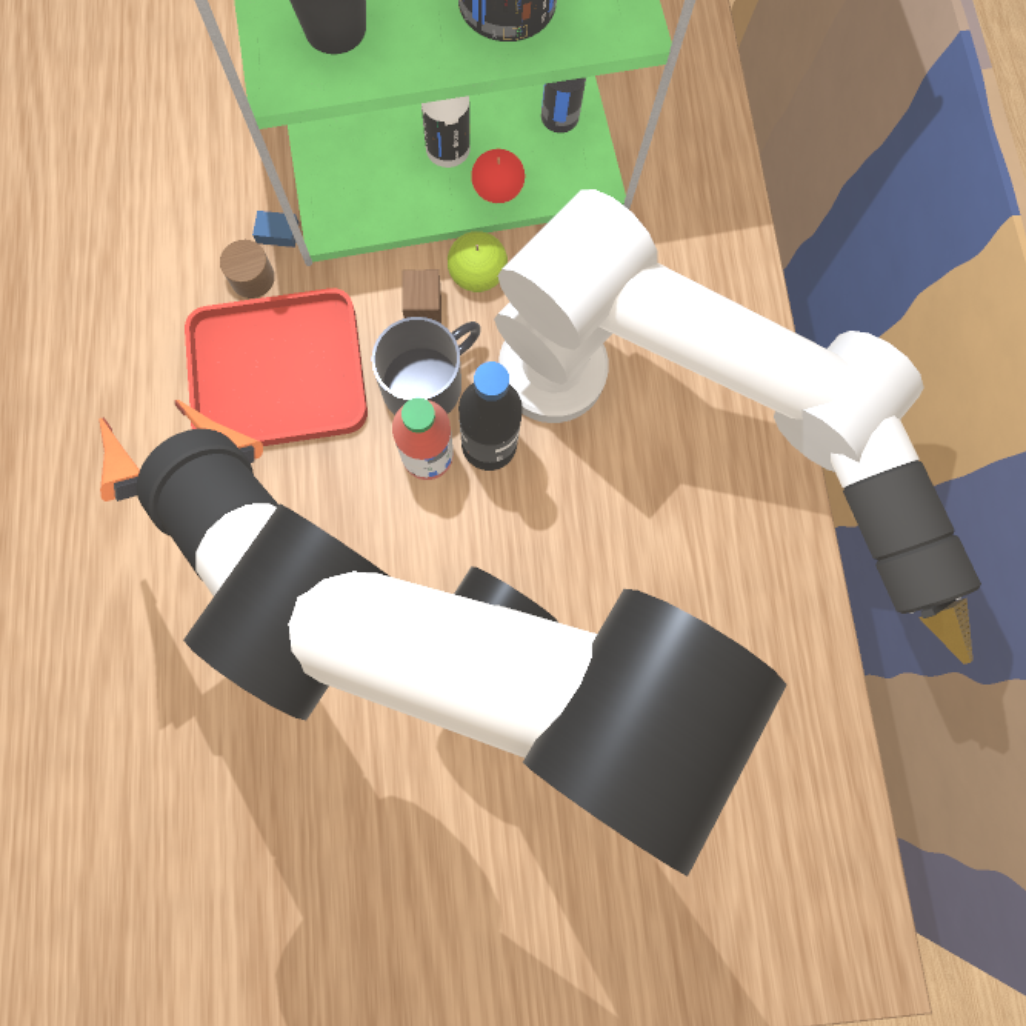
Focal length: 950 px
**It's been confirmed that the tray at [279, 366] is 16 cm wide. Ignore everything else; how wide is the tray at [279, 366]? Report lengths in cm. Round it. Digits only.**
16

